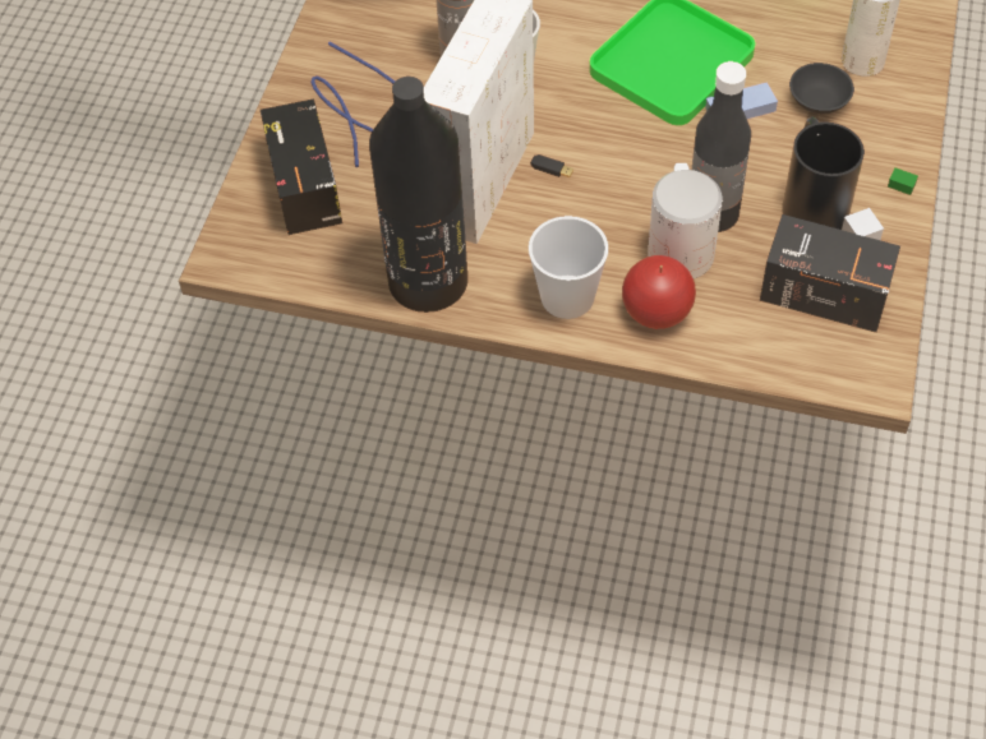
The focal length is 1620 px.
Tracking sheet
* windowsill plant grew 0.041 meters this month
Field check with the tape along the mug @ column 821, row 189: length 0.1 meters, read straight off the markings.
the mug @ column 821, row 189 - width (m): 0.07
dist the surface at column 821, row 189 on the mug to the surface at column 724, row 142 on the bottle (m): 0.12
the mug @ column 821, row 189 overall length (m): 0.1
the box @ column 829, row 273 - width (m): 0.11
